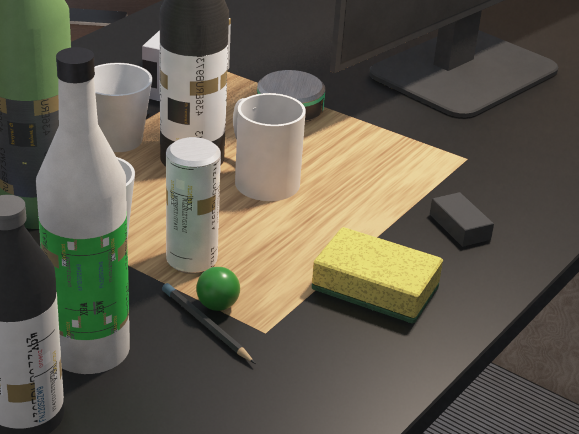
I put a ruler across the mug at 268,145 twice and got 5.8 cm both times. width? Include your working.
True size = 5.8 cm (from the question)
No estimate is needed, so the answer is 5.8 cm.
